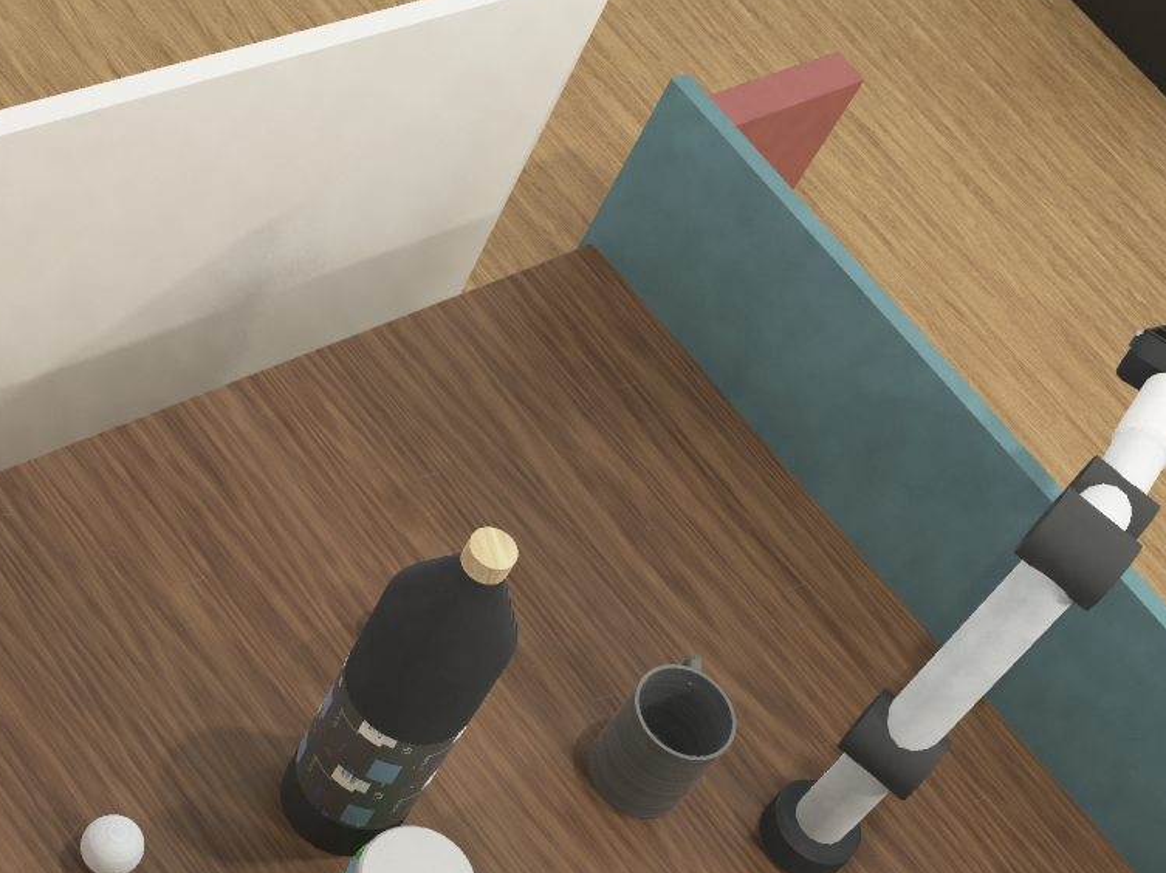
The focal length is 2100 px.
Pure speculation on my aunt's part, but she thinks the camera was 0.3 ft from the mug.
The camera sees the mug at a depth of 5.1 ft.
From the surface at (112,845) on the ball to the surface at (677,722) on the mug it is 1.4 ft.
